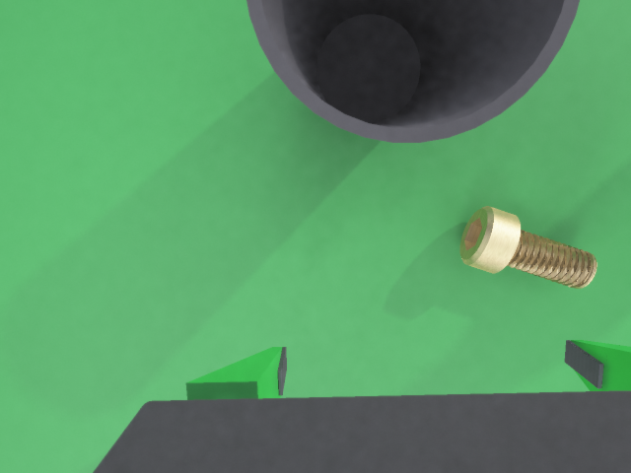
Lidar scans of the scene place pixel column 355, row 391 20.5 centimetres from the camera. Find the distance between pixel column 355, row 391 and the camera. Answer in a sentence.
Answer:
It's 20.5 centimetres.
